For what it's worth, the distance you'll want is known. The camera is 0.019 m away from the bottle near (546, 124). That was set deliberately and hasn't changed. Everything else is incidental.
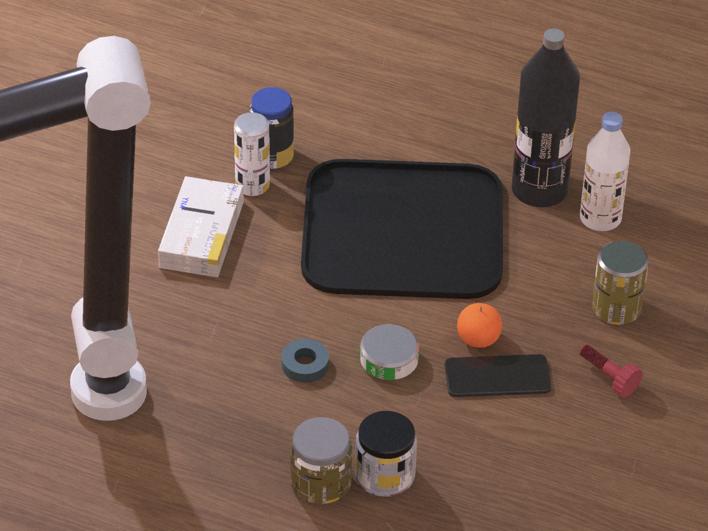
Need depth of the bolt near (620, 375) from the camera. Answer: Around 3.7 m
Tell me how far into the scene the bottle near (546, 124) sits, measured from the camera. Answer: Roughly 3.87 m. The 0.019 m figure must have the wrong number or unit.
